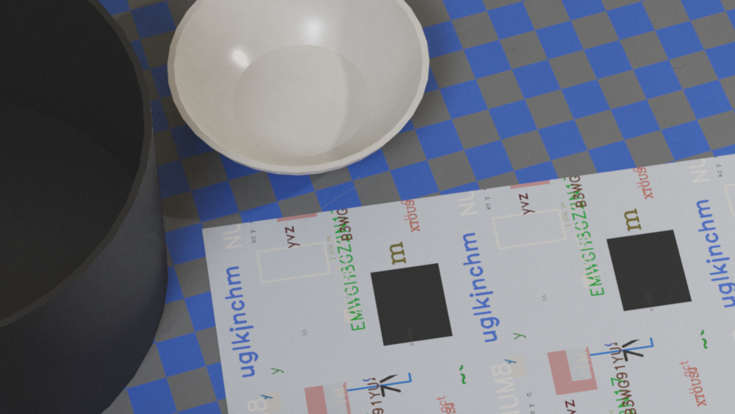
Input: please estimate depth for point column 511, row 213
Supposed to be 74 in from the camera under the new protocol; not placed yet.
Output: Approx. 44.2 in
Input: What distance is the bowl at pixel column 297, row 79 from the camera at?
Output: Approx. 45.6 in
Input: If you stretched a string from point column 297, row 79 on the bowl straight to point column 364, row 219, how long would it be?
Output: Approx. 3.1 in
